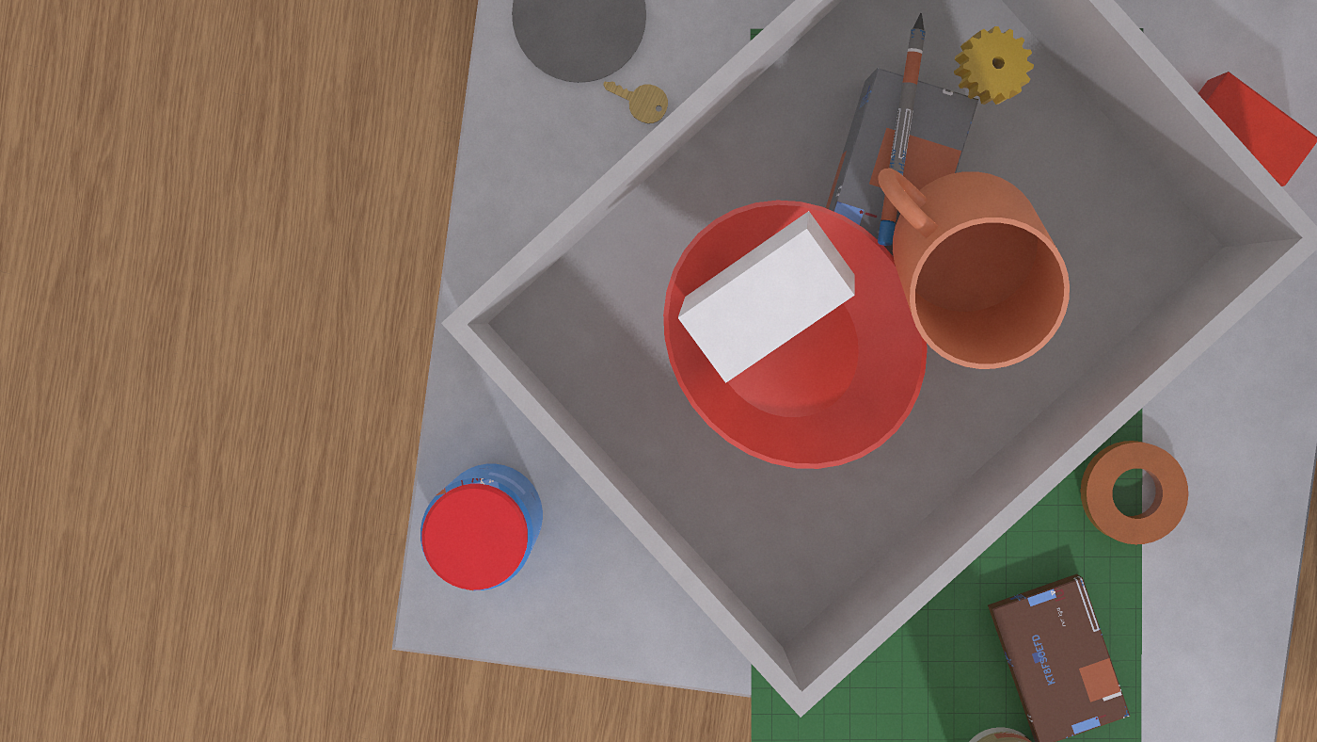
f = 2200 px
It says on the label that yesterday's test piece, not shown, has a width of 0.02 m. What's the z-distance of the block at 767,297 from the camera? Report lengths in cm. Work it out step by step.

Real span ≈ 5.3 cm
Edges: (740, 259), (793, 336)
Span in the image = sqrt((793 - 740)^2 + (336 - 259)^2) = 93 px
Distance from the camera = focal length * real span / span in the image = 2200 * 5.3 / 93 = 125.4 cm
